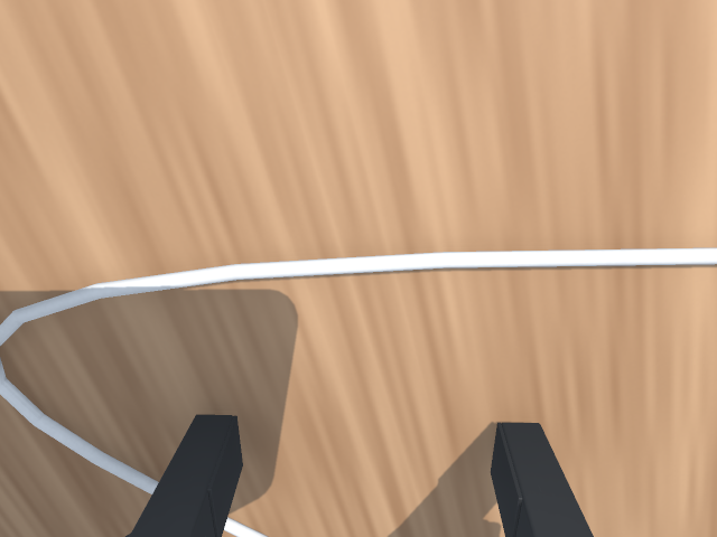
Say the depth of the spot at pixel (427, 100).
about 9.1 cm
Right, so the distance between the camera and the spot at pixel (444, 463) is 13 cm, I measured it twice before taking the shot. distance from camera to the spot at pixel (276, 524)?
about 14.1 cm
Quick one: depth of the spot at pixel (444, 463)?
13 cm
